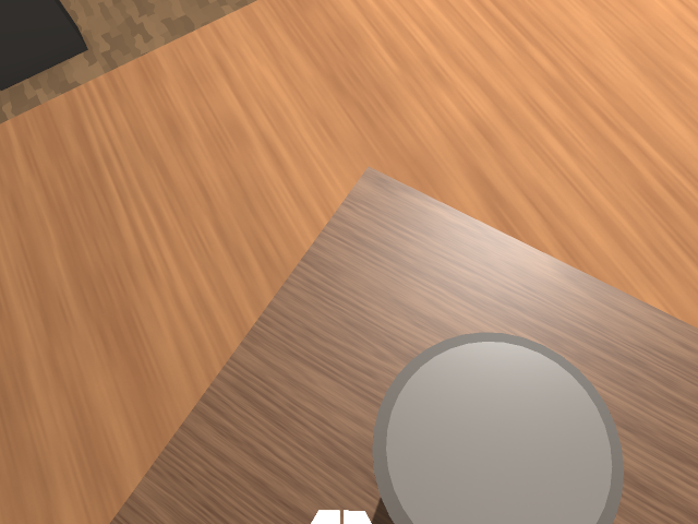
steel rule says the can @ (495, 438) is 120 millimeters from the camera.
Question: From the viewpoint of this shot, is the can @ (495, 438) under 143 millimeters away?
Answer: yes

